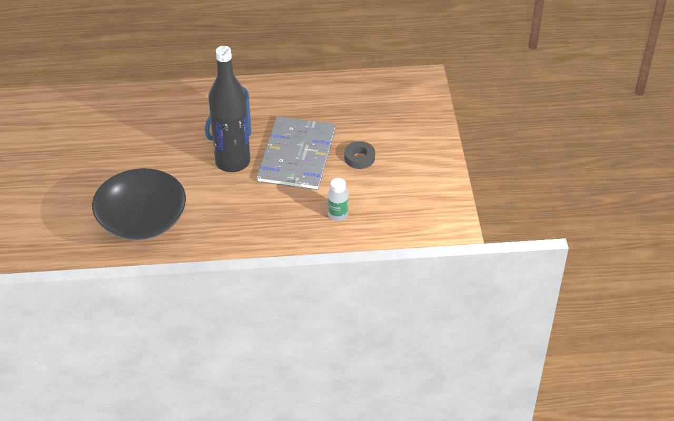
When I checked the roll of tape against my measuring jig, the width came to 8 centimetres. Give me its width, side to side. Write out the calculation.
Real size = 8.0 cm (given)
No estimate is needed, so the answer is 8.0 cm.
